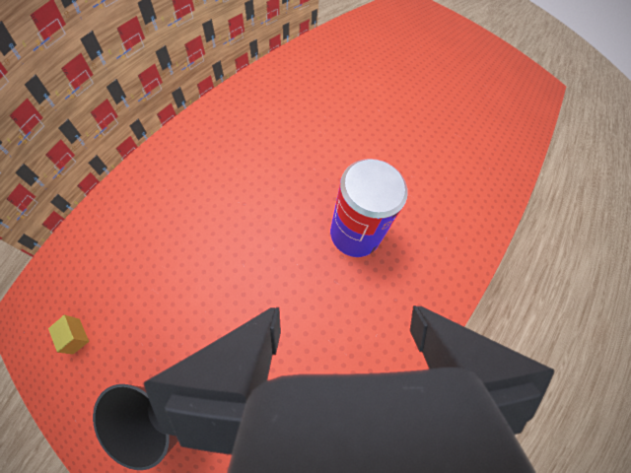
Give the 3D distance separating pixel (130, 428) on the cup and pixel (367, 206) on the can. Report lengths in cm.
34.3 cm

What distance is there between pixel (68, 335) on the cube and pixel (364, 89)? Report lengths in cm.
58.9 cm

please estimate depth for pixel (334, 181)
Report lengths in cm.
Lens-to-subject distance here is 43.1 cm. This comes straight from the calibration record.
43.1 cm

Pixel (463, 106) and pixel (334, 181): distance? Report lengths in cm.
31.1 cm

